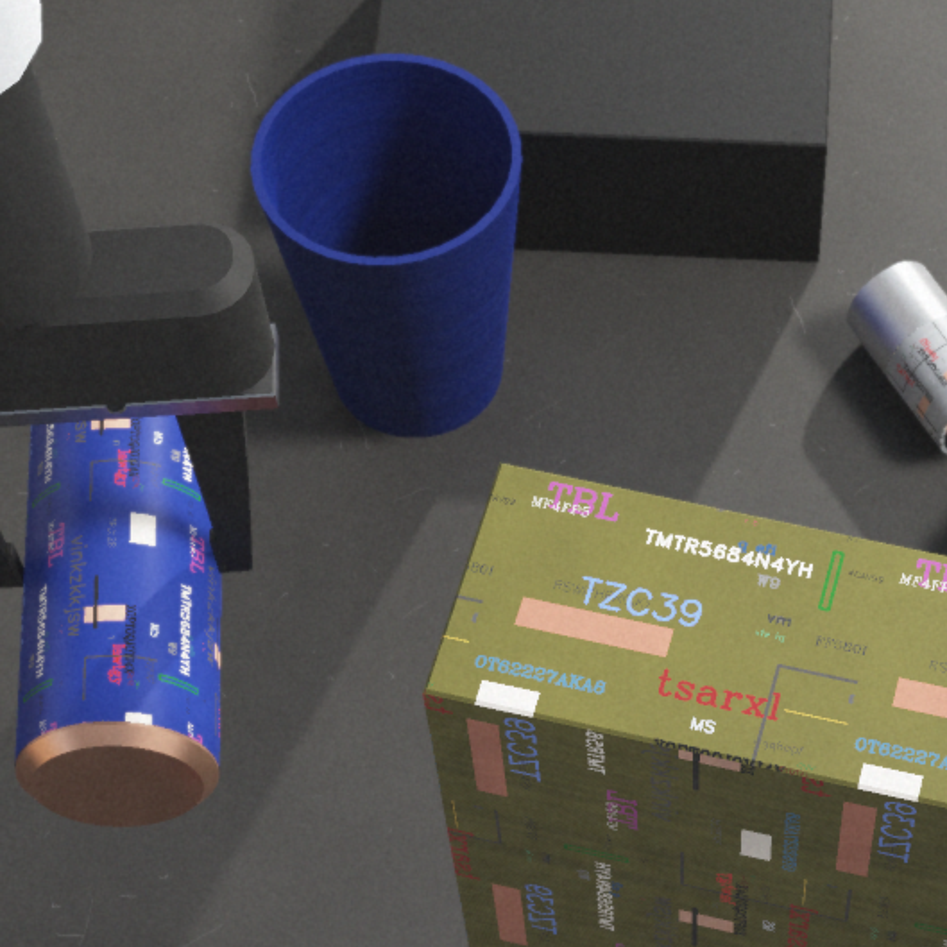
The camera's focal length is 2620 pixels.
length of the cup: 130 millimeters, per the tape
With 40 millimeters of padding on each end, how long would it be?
210 millimeters.
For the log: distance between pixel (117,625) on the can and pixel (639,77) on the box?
336 millimeters.
